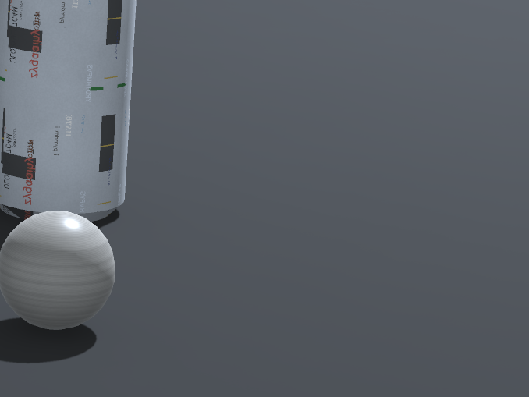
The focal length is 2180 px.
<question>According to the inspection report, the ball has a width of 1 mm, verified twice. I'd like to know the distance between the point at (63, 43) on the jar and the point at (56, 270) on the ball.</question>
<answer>165 mm</answer>
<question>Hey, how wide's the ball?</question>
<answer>1 mm can't be right. It looks like about 42 mm.</answer>
